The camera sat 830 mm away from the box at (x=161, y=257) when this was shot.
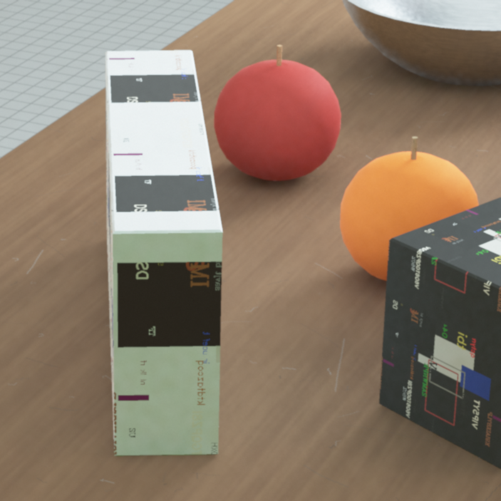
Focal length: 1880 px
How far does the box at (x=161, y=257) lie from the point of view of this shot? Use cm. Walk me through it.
Depth = 83.0 cm, as given
Answer: 83.0 cm
